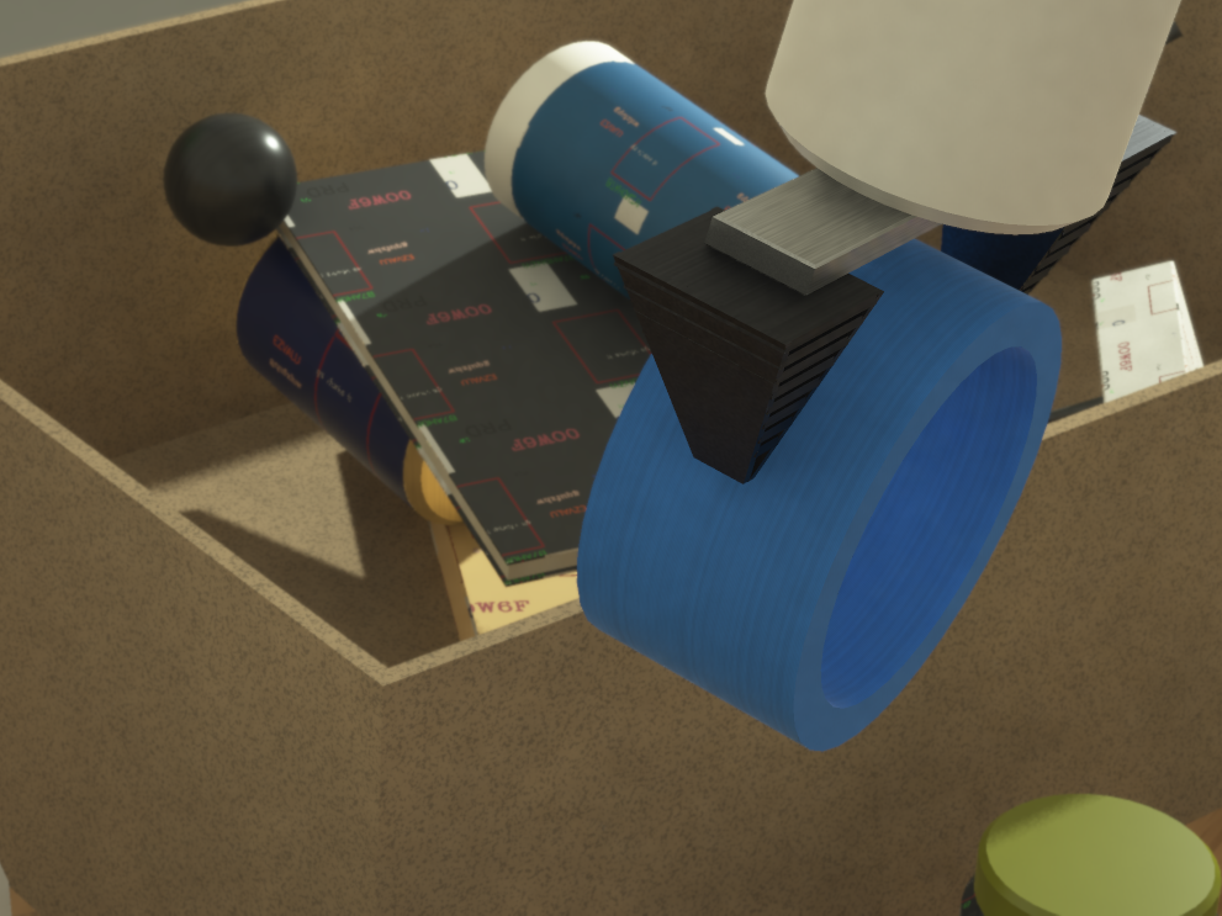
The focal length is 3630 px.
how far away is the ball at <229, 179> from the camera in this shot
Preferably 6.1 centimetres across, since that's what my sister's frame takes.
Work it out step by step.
Actual size ≈ 4.6 cm
Opposite edges: (163, 179), (296, 179)
Size in pixels = 296 − 163 = 133 px
Depth = focal length × actual size ÷ size in pixels = 3630 × 4.6 ÷ 133 = 125.5 cm
